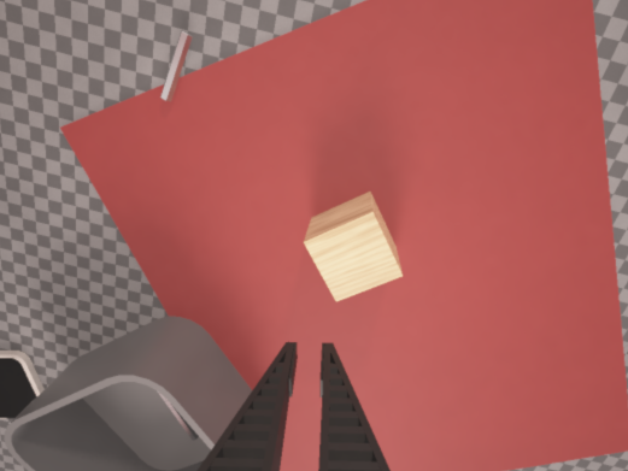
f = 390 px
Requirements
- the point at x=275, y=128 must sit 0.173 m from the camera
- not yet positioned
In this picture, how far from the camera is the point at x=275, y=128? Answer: Roughly 0.235 m.
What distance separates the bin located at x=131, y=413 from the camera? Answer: Close to 0.333 m.
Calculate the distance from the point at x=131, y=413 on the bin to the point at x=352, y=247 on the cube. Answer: Just about 0.257 m.
